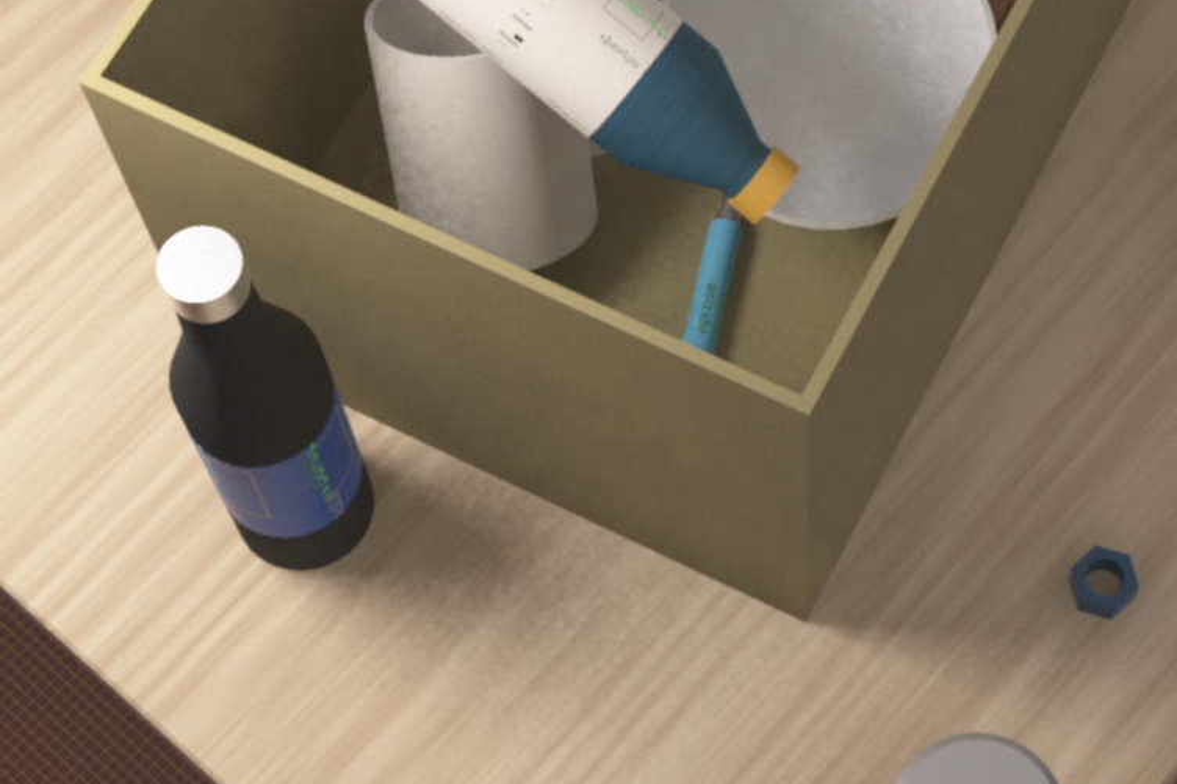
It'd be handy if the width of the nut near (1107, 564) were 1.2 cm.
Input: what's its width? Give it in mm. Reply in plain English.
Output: Approximately 29 mm.
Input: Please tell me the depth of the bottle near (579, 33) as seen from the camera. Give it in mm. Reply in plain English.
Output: Estimated at 1076 mm.
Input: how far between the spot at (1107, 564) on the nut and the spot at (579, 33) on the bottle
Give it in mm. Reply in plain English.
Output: I'd say 317 mm.
